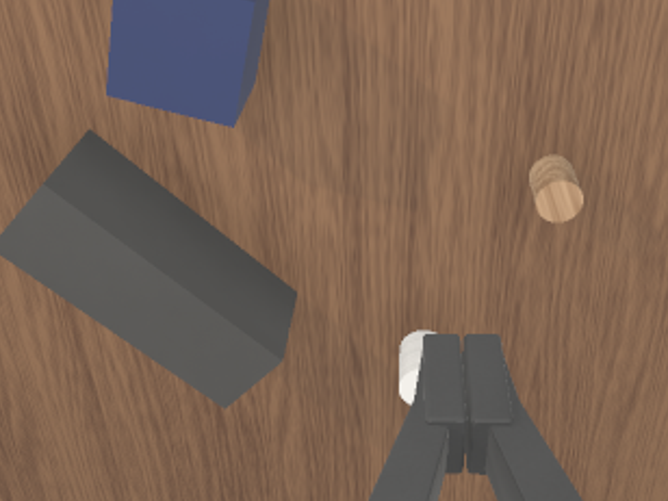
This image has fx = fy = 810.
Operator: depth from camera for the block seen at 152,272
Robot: approx. 363 mm
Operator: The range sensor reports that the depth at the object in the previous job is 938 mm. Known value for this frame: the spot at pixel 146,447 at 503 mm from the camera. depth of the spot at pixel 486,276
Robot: approx. 417 mm
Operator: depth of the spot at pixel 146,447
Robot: 503 mm
